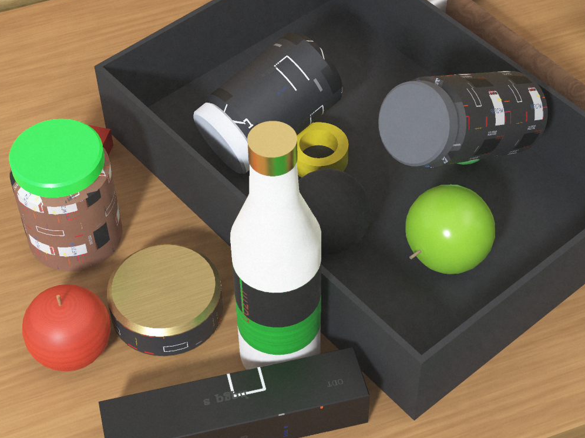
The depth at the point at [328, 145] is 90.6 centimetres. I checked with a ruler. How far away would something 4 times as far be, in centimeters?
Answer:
362.4 cm.
